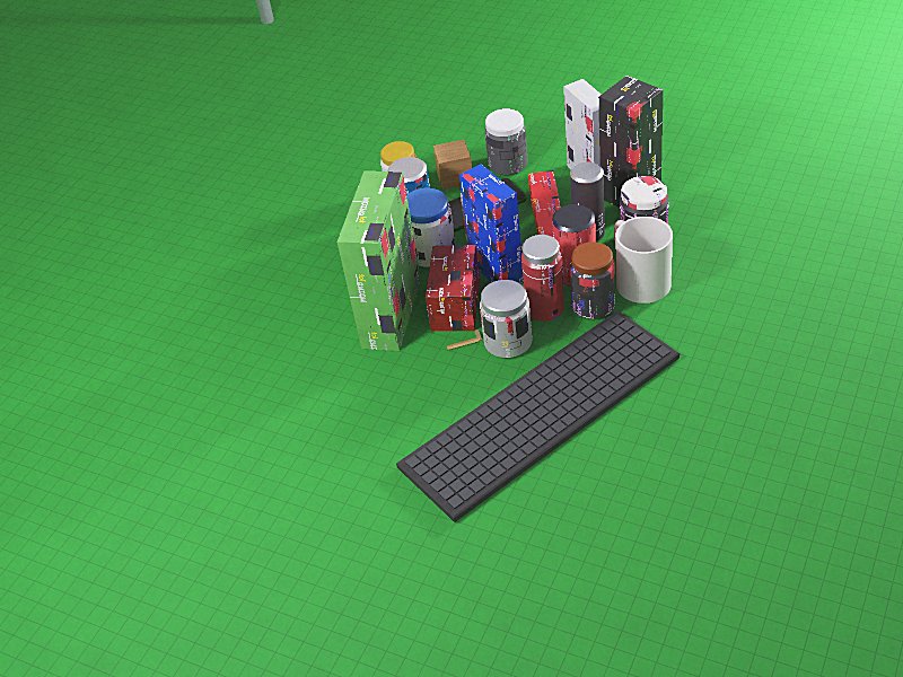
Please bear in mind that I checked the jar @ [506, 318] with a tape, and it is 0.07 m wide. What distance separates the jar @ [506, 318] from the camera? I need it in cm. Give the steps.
Real size = 7.0 cm (given)
Opposite edges: (482, 321), (529, 316)
Size in the image = sqrt((529 - 482)^2 + (321 - 316)^2) = 47 px
Focal length ≈ 1210 px
Distance = focal length * real size / size in the image = 1210 * 7.0 / 47 = 180.2 cm
